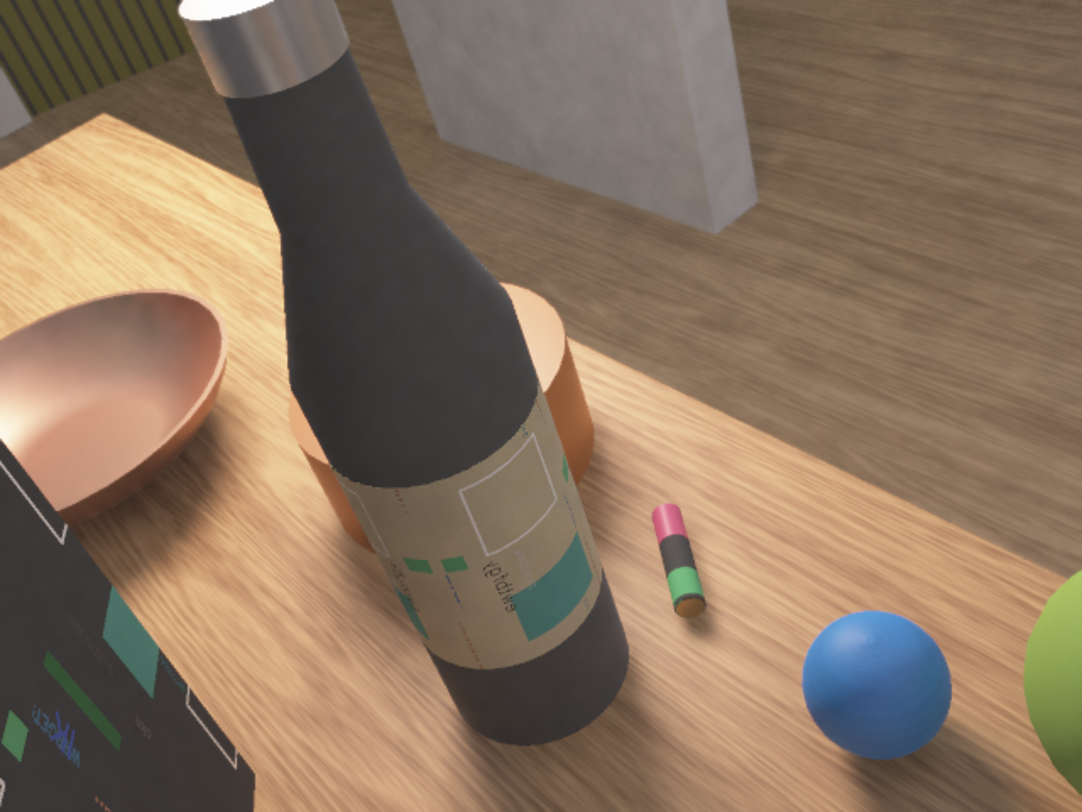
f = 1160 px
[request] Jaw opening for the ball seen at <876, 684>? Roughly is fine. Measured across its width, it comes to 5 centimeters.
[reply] 5 centimeters
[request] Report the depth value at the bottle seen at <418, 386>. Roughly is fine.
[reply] The depth is 35 centimeters.
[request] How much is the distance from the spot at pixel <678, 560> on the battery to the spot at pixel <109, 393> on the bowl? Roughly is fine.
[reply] 42 centimeters
